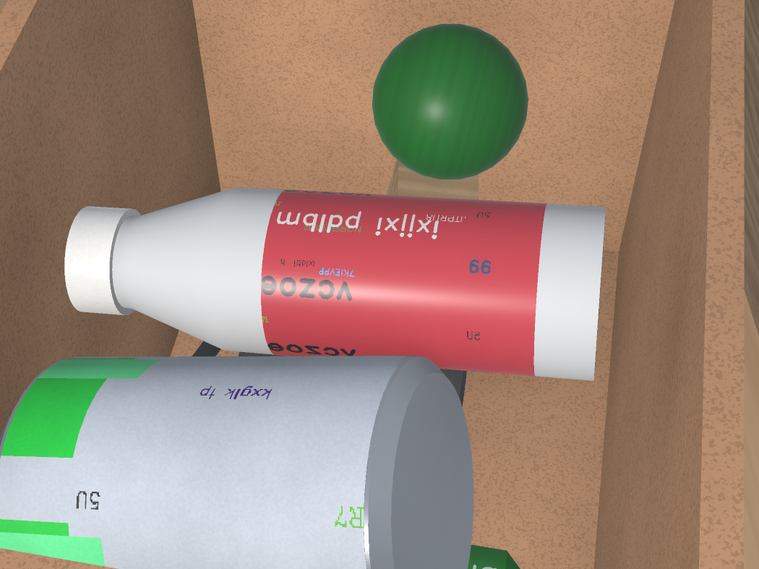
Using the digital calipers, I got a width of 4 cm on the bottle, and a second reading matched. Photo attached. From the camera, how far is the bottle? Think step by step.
True span ≈ 4.0 cm (your figure)
Opposite edges: (326, 355), (338, 193)
Apparent span = √((338 - 326)² + (355 - 193)²) = 162 px
Focal length ≈ 1280 px
Depth = focal length · true span / apparent span = 1280 · 4.0 / 162 = 31.6 cm
